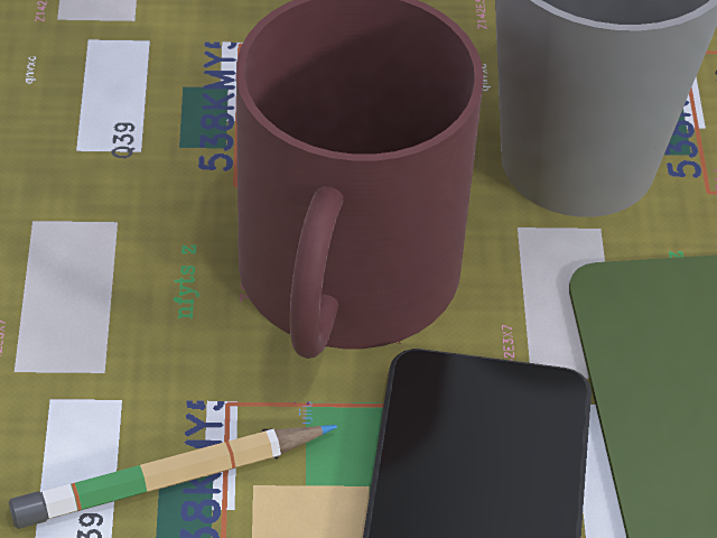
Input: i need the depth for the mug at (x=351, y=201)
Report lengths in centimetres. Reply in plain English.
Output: I'd estimate 65.9 cm.
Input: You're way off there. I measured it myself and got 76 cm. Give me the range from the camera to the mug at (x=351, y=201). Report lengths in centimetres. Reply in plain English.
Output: Depth: 76 cm.
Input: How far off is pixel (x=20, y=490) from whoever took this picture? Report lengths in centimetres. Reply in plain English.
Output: 77.8 cm from the camera.
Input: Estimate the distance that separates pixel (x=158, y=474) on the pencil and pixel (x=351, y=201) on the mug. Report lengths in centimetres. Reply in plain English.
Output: Straight line: 13 cm.
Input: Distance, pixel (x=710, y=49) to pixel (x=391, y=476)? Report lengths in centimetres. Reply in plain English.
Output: Straight line: 30.4 cm.
